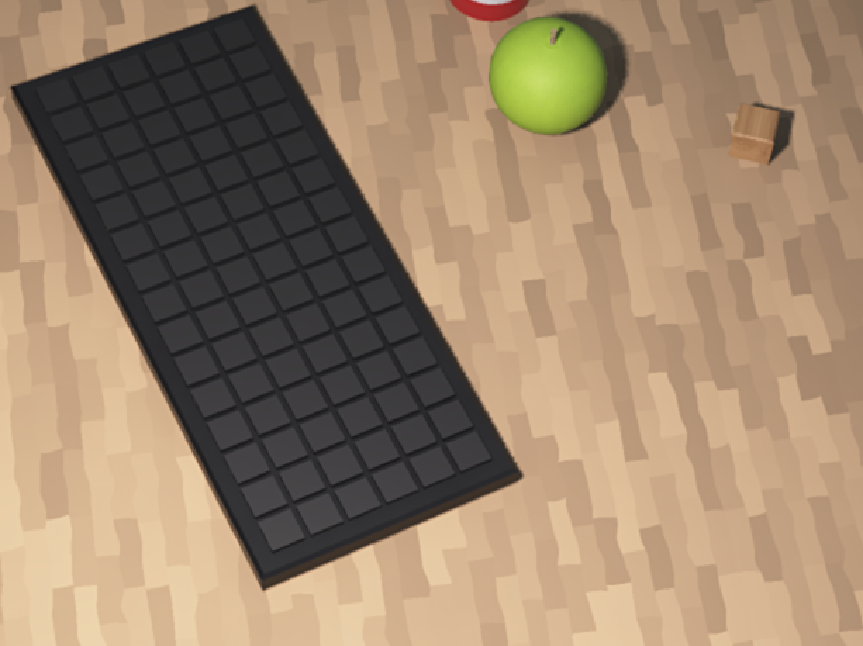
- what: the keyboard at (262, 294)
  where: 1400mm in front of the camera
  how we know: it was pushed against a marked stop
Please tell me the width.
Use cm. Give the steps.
Depth ≈ 140.0 cm (your figure)
Endpoints: (138, 347), (377, 226)
Apparent size = √((377 − 138)² + (347 − 226)²) = 268 px
Focal length ≈ 2470 px
Actual size = depth × apparent size ÷ focal length = 140.0 × 268 ÷ 2470 = 15.2 cm
